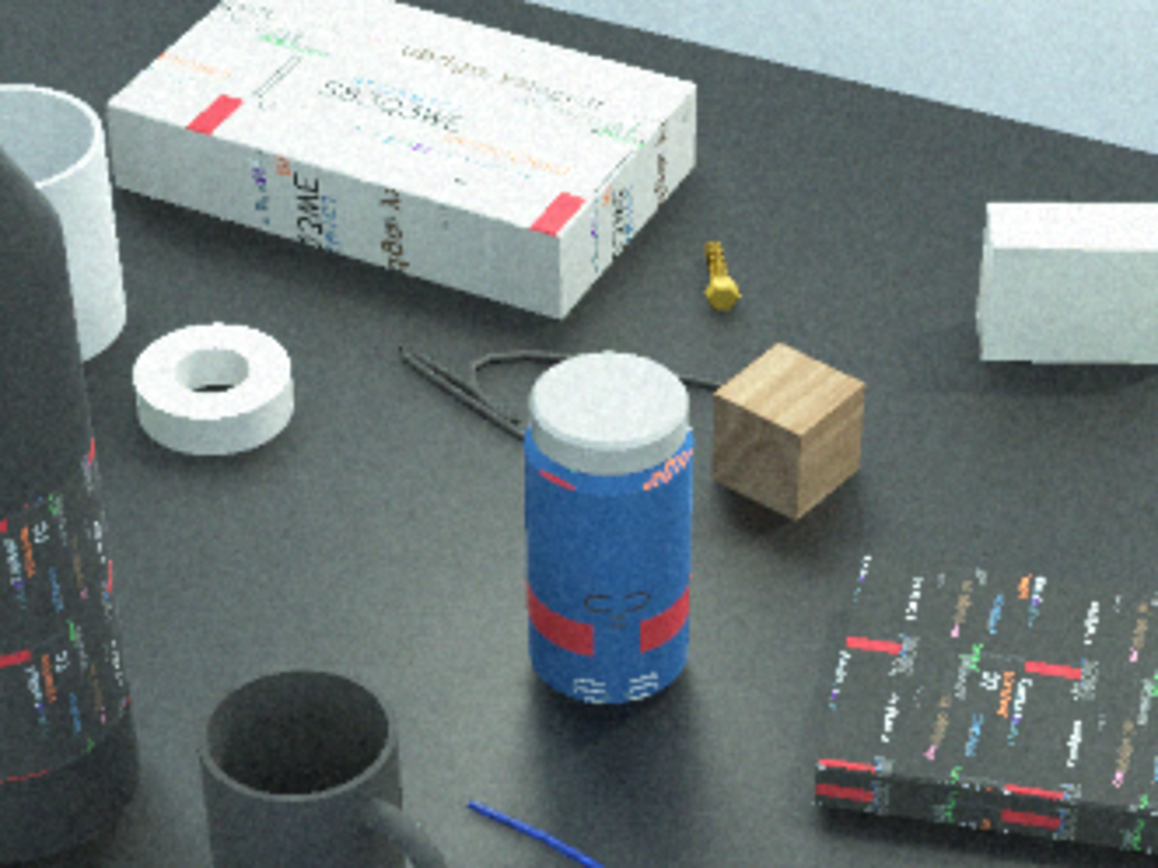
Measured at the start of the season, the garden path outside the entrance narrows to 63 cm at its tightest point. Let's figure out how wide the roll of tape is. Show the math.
Depth ≈ 127.3 cm
Opposite edges: (138, 390), (288, 390)
Span in the image = 288 − 138 = 150 px
Focal length ≈ 3110 px
Actual span = depth × span in the image ÷ focal length = 127.3 × 150 ÷ 3110 = 6.1 cm
